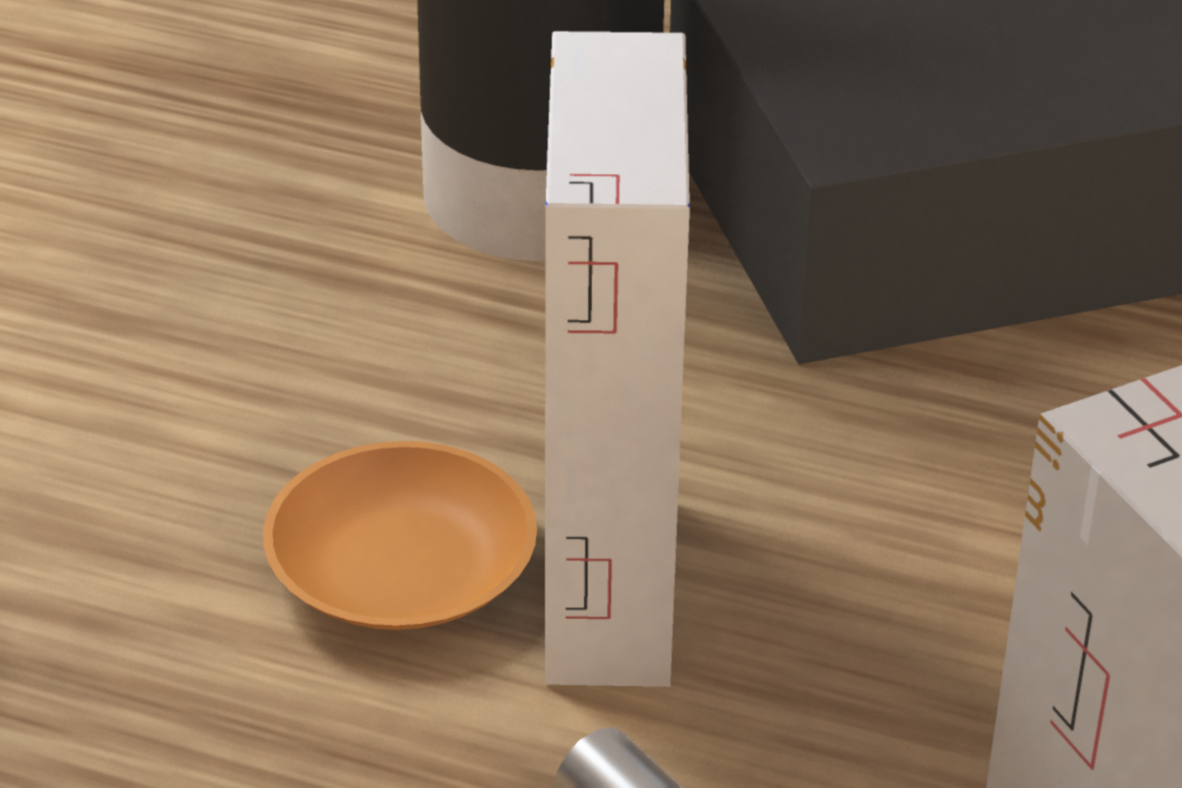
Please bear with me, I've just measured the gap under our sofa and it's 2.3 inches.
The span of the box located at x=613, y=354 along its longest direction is 8 inches.
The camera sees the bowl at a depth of 36 inches.
